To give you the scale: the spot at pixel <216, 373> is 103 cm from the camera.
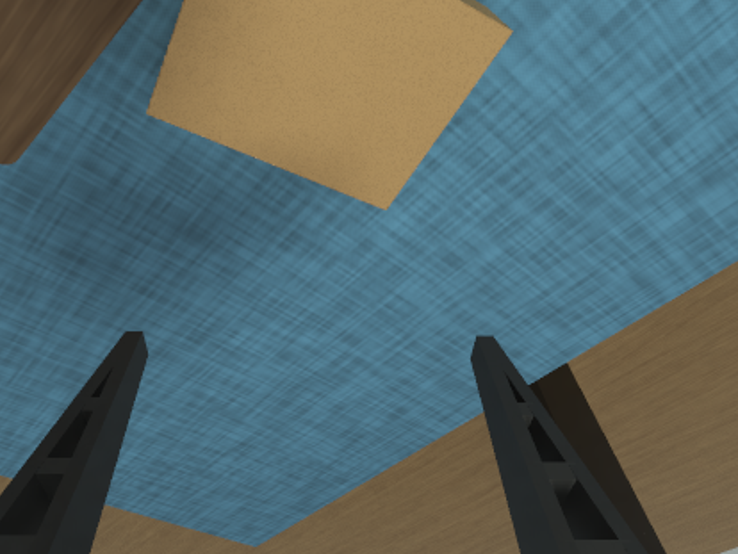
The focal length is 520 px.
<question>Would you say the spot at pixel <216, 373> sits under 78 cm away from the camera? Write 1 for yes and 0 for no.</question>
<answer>0</answer>
